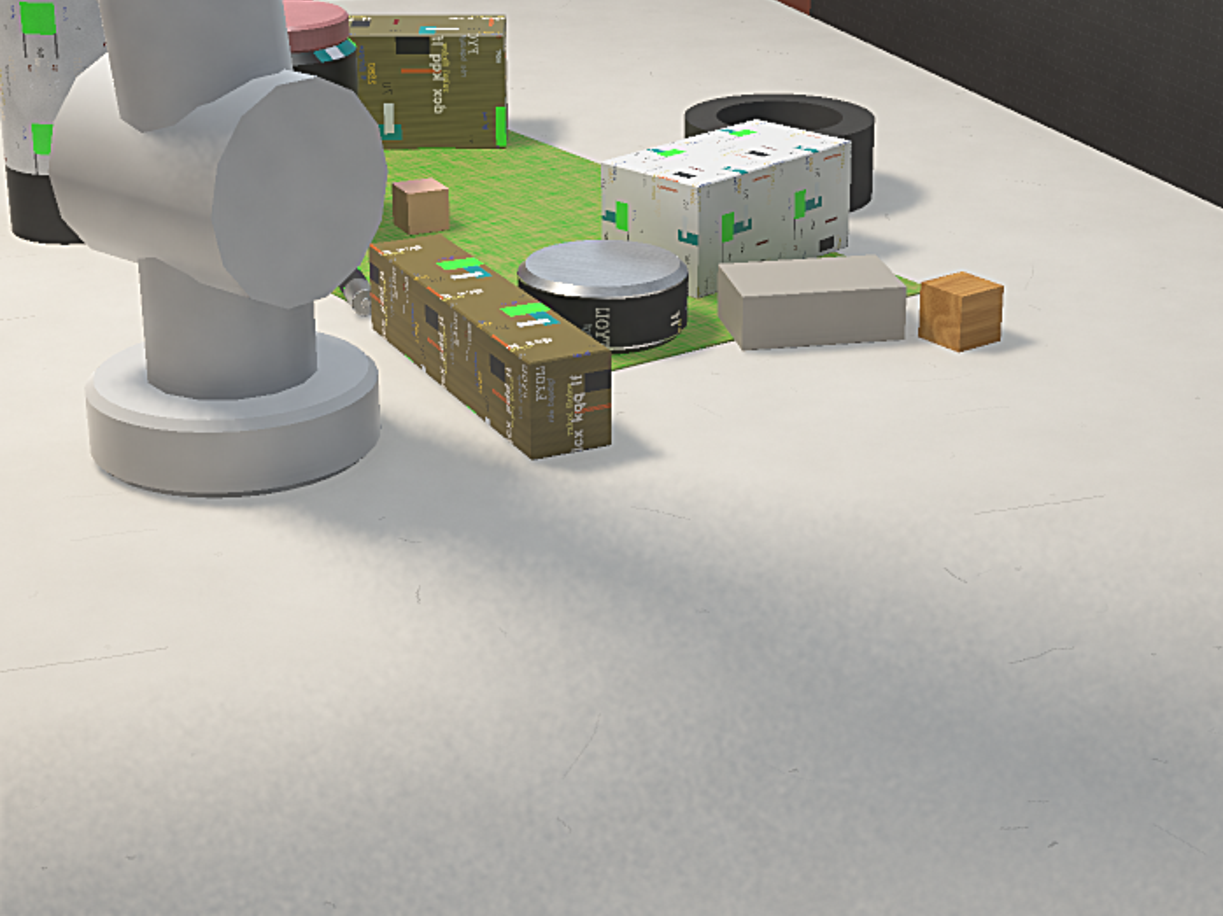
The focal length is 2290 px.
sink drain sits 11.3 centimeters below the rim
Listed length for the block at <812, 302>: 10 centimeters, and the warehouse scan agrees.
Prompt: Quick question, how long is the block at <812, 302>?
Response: 10 centimeters

